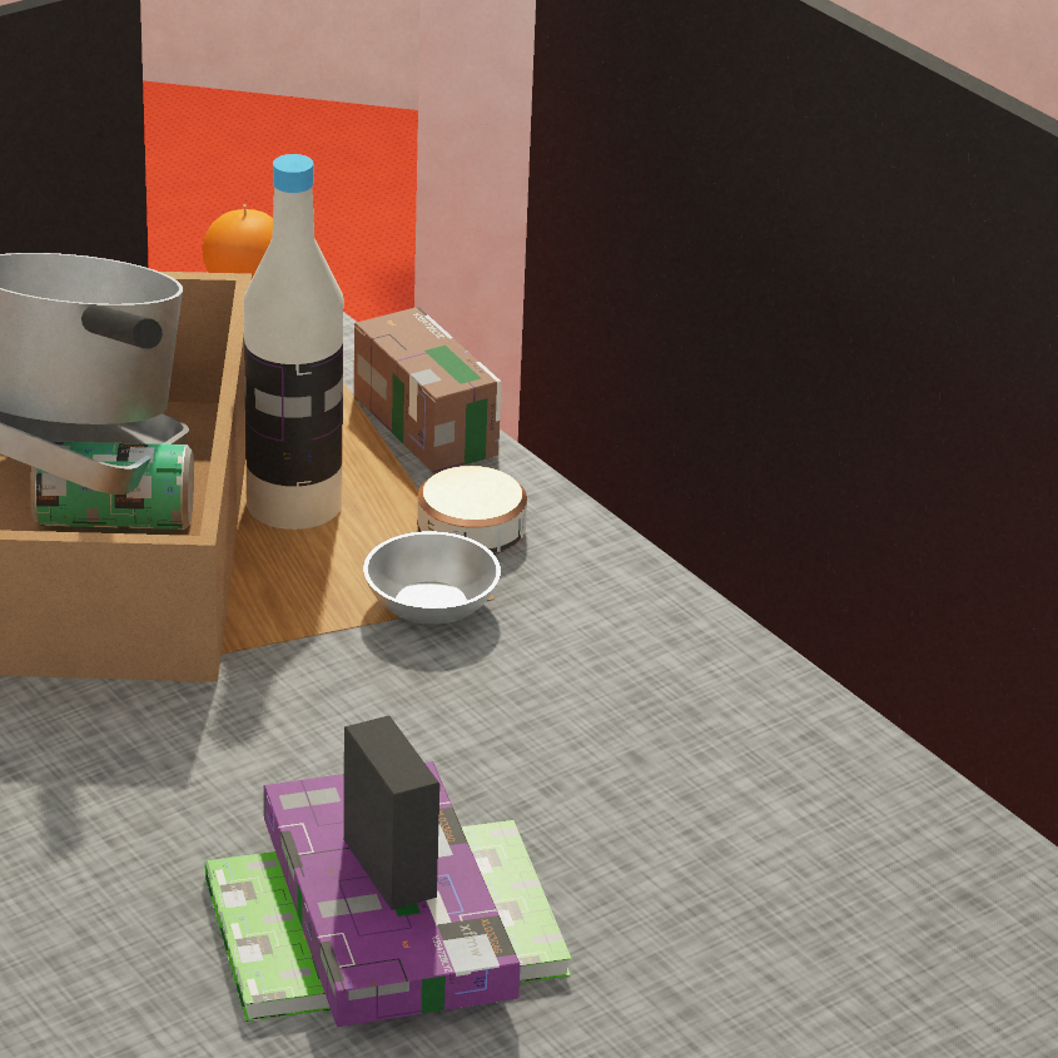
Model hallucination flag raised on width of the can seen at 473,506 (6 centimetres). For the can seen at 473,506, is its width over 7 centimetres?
Yes.
